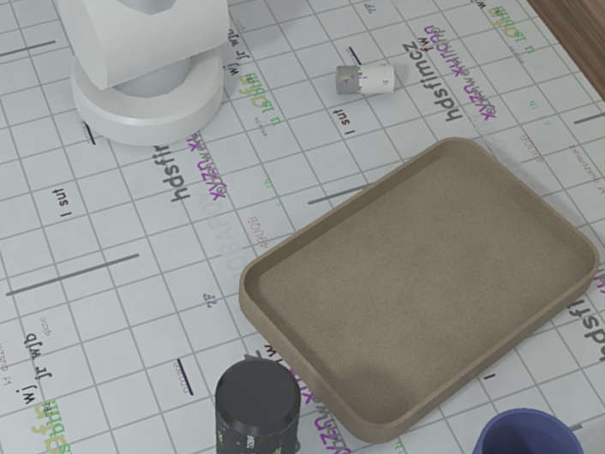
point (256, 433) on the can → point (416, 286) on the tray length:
261 millimetres
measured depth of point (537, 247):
895 millimetres
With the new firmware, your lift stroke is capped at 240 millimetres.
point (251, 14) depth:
1042 millimetres
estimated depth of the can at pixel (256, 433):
647 millimetres
